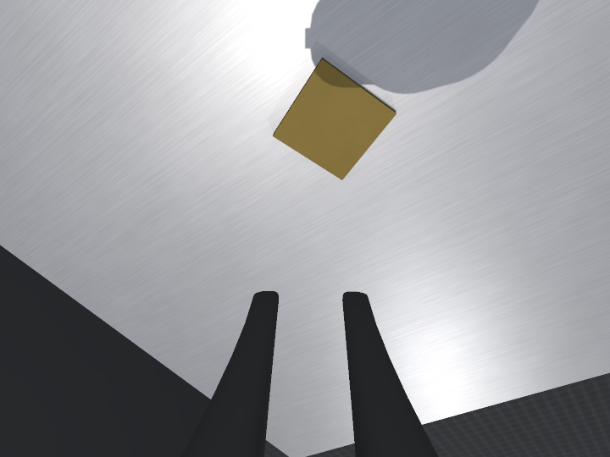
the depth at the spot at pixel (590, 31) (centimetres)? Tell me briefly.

26.1 centimetres.

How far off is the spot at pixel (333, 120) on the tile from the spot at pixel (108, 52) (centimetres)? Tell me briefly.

Around 17.5 centimetres.

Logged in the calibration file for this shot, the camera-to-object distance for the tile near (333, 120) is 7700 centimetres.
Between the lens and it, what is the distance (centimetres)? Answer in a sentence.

I think there's been a mix-up: it looks like 29.8 centimetres, not 7700 centimetres.

